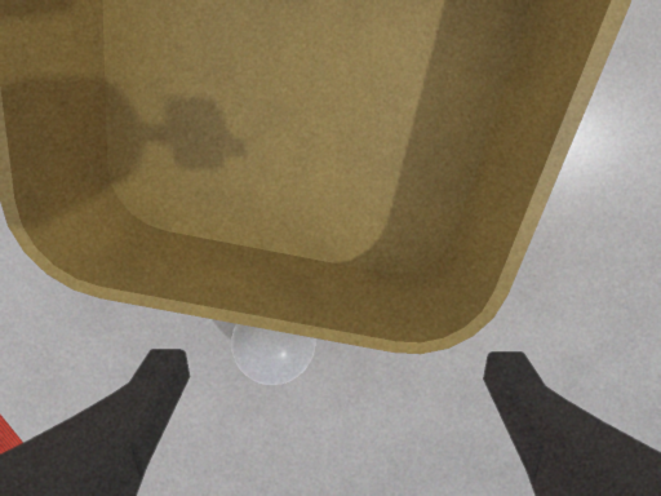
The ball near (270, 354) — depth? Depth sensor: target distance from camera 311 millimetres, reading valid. 311 millimetres
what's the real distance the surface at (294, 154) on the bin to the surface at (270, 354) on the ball 155 millimetres
